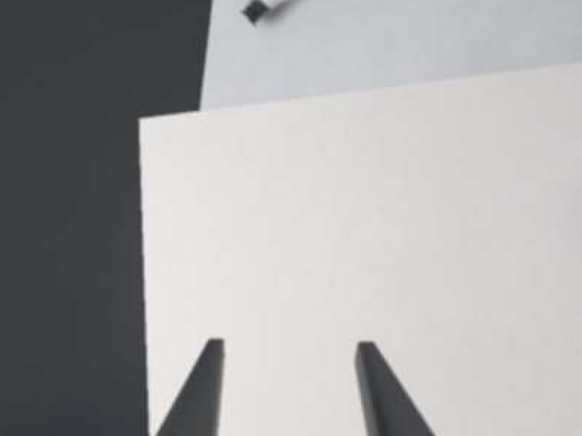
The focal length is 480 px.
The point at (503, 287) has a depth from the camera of 215 millimetres.
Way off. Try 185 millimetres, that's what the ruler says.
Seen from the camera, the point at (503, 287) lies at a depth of 185 millimetres.
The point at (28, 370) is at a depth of 950 millimetres.
